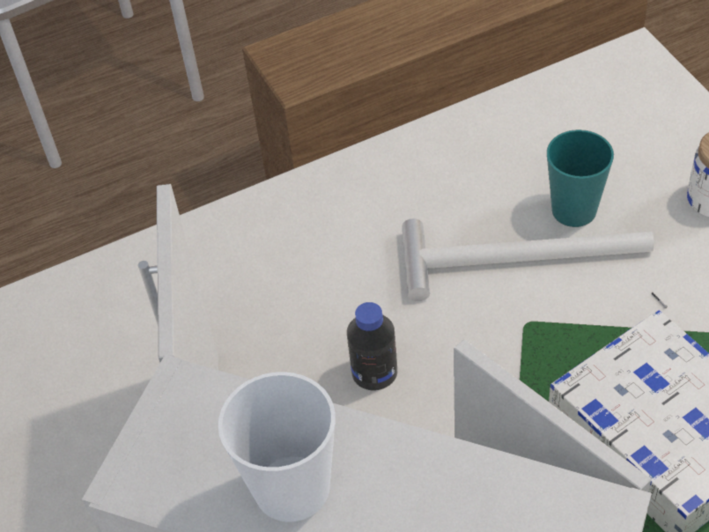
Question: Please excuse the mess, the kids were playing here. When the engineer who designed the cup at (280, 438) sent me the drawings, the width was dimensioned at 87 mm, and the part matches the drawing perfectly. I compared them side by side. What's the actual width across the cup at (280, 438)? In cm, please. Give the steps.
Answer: Real size = 8.7 cm (from the question)
No estimate is needed, so the answer is 8.7 cm.
